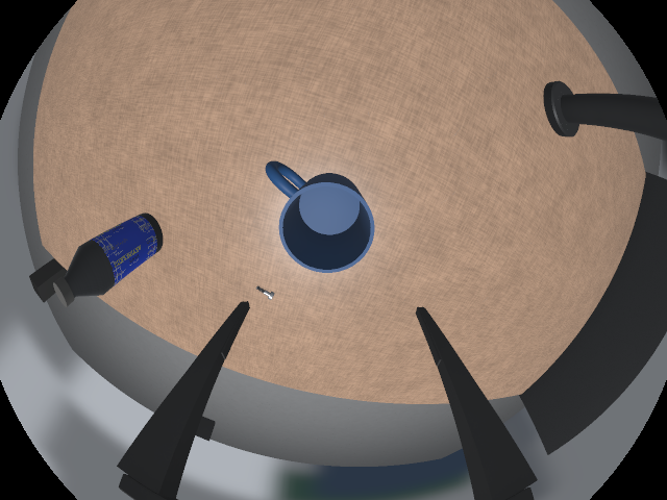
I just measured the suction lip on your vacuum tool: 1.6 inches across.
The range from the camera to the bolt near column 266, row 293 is 11.2 inches.
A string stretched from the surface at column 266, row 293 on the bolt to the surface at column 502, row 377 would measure 25.7 inches.
